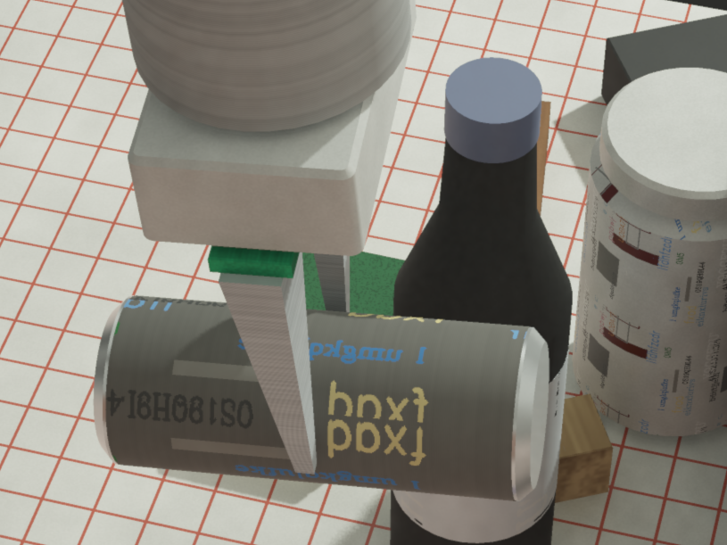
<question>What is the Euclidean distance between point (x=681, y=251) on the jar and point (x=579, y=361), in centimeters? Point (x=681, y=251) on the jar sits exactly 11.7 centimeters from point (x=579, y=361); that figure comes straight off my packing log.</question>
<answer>11.7 centimeters.</answer>
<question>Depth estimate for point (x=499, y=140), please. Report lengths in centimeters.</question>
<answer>95.9 centimeters.</answer>
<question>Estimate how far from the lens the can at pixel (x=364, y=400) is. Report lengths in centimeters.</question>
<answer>92.9 centimeters.</answer>
